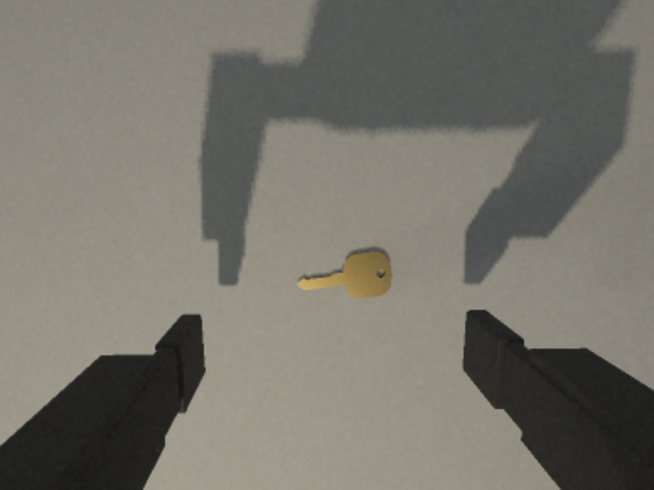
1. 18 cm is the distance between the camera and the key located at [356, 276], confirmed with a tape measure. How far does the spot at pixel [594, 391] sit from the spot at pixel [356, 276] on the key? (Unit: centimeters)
Straight line: 10.2 cm.
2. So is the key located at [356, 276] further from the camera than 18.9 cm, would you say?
No.
